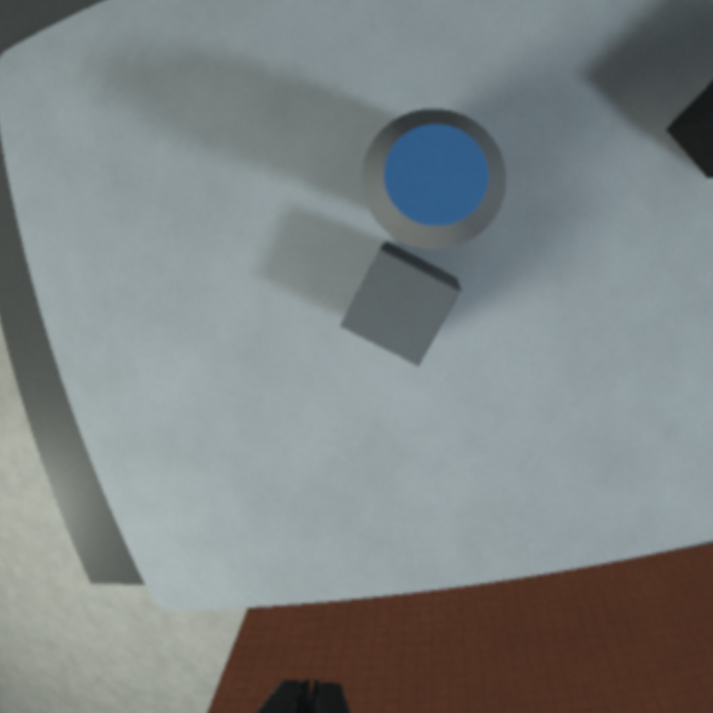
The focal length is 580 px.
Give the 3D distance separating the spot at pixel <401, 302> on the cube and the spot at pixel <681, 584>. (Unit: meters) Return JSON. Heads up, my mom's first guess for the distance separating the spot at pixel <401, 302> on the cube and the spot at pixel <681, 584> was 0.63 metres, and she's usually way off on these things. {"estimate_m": 0.631}
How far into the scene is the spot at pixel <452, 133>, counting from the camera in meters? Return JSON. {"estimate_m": 0.157}
